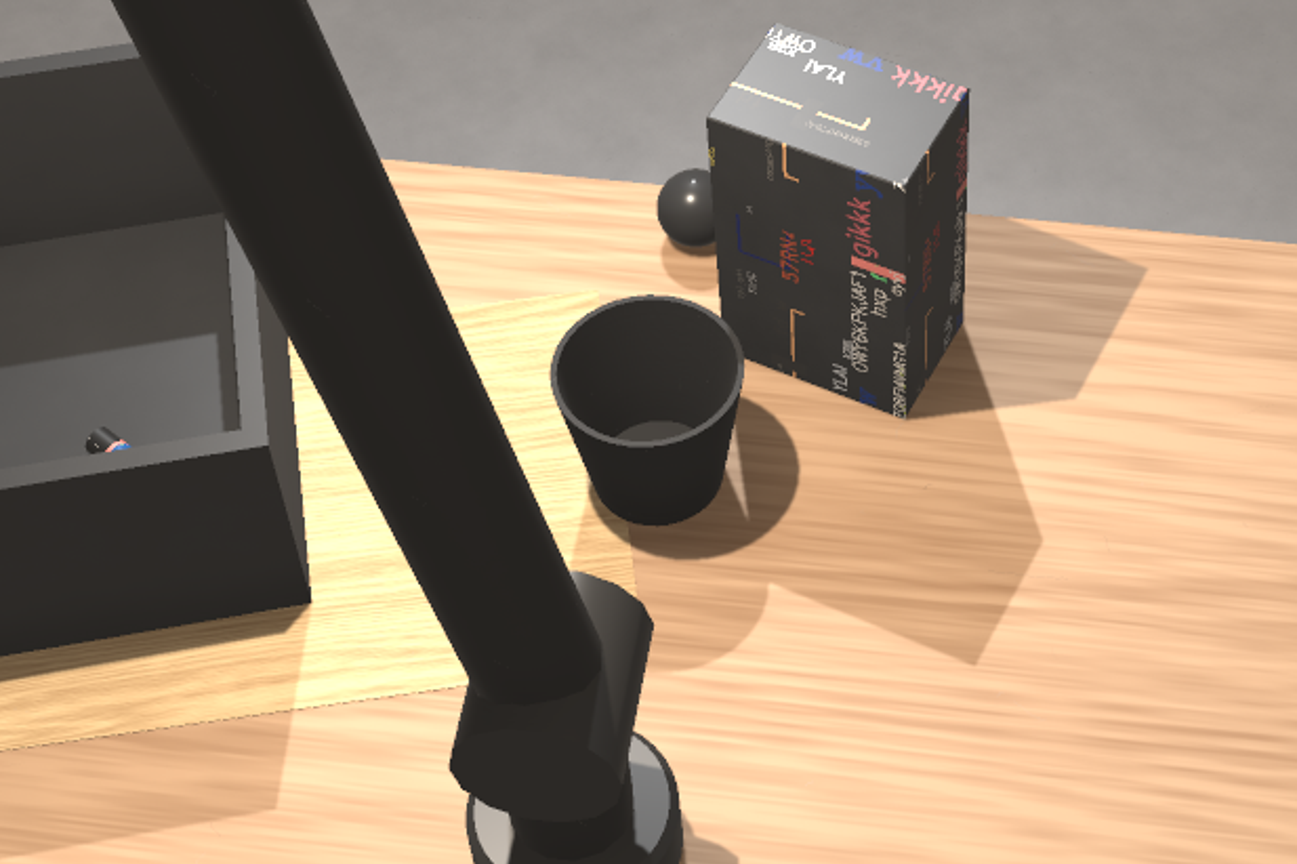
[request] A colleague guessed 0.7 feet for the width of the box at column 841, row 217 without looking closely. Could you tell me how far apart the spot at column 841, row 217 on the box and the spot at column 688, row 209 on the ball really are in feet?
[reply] About 0.5 feet.
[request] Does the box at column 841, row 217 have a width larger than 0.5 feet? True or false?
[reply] False.
